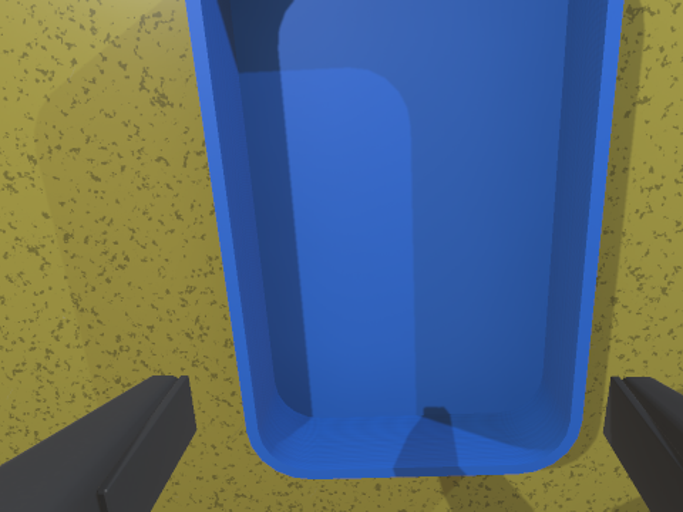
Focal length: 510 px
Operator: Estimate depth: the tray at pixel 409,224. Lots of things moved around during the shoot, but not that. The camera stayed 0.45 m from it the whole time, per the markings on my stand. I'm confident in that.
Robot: 0.45 m.
